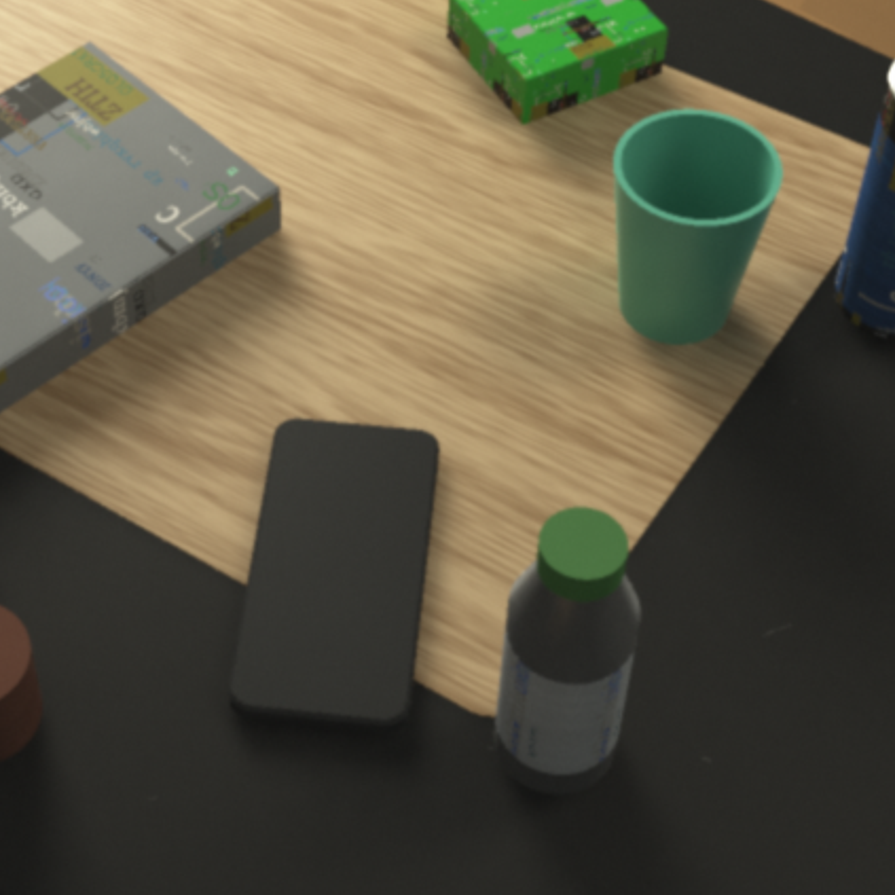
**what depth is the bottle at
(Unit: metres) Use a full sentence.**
The bottle sits 0.71 m from the camera.

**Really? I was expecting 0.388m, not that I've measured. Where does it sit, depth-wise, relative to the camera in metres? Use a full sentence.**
Seen from the camera, the bottle lies at a depth of 0.71 m.

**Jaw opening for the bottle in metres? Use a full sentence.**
Measured across, the bottle comes to 0.044 m.

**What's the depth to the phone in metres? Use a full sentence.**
The phone has a depth from the camera of 0.837 m.

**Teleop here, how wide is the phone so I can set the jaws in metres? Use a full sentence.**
The width across the phone works out to 0.07 m.

